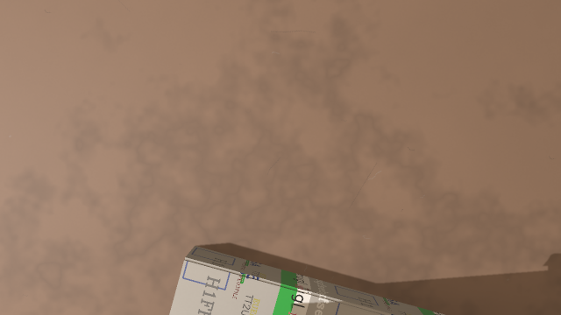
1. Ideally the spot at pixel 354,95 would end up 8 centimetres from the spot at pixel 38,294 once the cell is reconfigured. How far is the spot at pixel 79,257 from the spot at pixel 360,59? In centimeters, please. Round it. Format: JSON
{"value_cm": 16}
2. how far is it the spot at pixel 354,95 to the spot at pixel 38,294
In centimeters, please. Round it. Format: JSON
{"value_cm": 17}
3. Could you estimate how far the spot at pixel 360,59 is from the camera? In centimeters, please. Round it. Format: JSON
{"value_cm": 19}
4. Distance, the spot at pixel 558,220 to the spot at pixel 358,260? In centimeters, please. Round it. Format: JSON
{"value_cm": 9}
